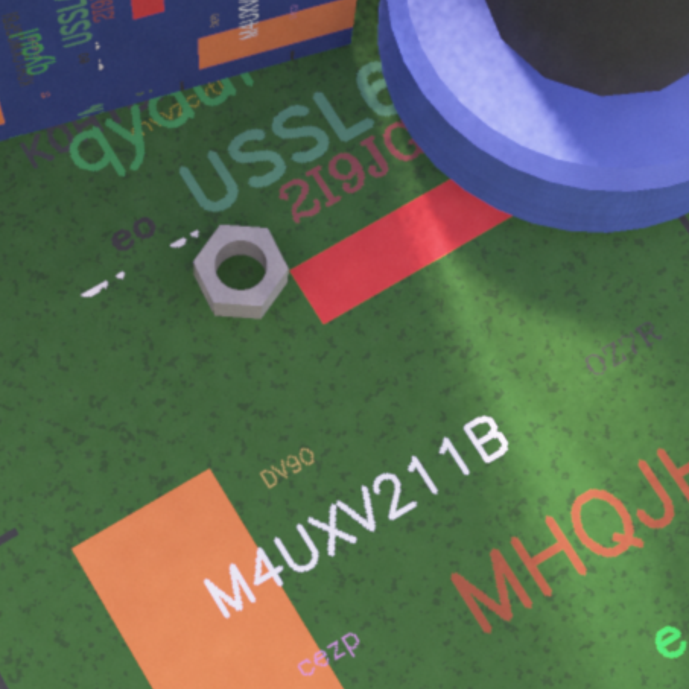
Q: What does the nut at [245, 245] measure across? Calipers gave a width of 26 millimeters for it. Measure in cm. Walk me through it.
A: True span = 2.6 cm (your figure)
No estimate is needed, so the answer is 2.6 cm.
